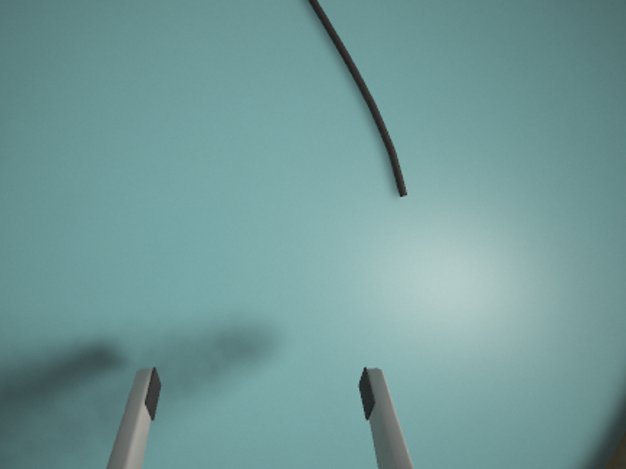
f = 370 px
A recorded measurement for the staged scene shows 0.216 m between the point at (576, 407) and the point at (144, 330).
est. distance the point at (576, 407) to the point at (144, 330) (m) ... 0.216
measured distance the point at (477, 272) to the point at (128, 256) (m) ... 0.108
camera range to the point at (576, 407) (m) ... 0.154
